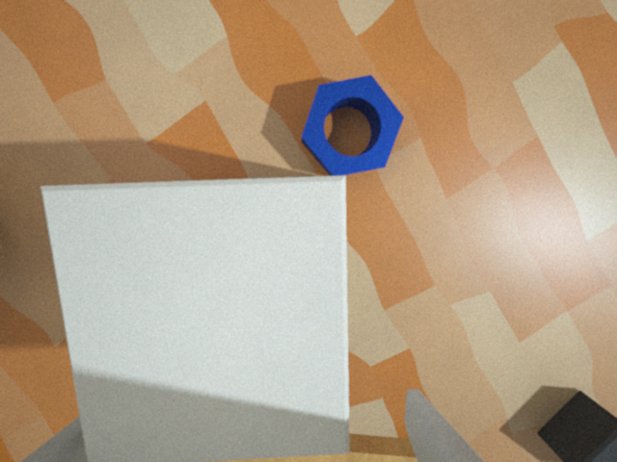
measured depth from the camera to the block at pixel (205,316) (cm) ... 7
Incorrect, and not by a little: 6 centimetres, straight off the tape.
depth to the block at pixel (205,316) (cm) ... 6
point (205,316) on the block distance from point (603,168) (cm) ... 15
